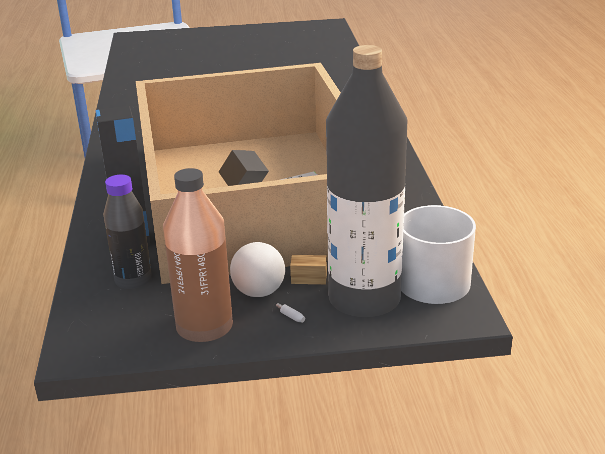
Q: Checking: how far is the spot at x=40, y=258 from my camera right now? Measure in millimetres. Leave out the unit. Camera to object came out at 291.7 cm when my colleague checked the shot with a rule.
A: 2917
